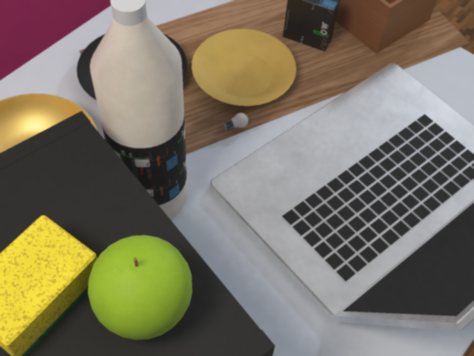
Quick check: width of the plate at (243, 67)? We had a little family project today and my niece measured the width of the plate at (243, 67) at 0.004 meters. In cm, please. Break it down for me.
0.004 meters can't be right, so I'll go by the picture.
Distance from the camera ≈ 92.2 cm
Edge pixels: (192, 67), (295, 67)
Size in the image = 295 - 192 = 103 px
Focal length ≈ 650 px
Actual size = distance from the camera * size in the image / focal length = 92.2 * 103 / 650 = 14.6 cm
